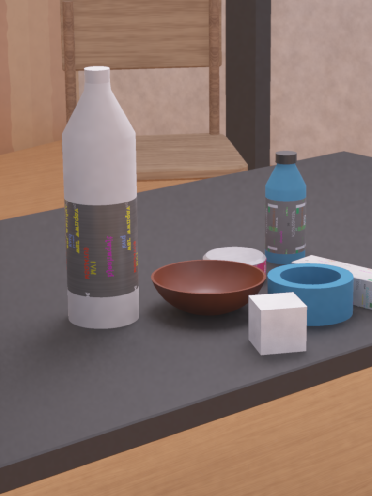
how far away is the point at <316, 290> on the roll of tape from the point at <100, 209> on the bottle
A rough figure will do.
0.3 m
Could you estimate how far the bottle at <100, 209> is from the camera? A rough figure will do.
1.6 m
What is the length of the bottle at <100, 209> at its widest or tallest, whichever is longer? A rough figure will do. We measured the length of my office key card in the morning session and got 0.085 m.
0.3 m
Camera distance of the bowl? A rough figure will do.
1.8 m
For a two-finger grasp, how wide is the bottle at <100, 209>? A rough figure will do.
0.1 m
